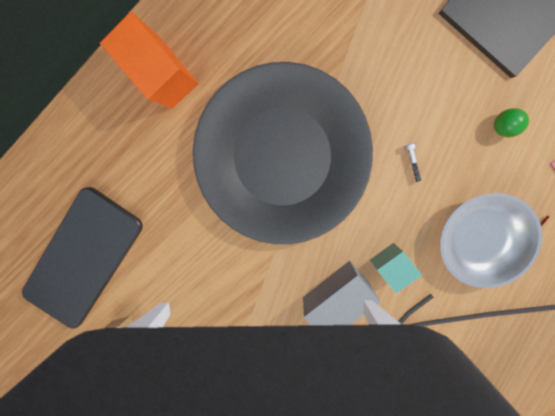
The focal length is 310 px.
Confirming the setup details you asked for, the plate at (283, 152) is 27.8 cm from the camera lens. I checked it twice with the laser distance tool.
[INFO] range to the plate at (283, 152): 27.8 cm
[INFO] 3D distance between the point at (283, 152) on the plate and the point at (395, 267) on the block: 14.1 cm
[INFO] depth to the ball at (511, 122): 24.7 cm
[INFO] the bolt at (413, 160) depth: 27 cm
